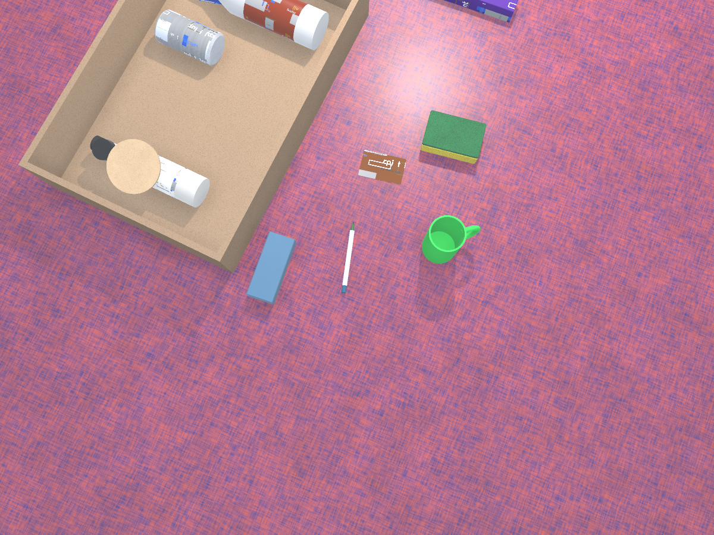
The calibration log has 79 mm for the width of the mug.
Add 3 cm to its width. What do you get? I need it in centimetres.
10.9 cm
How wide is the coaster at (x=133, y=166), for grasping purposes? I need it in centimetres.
approximately 8.2 cm
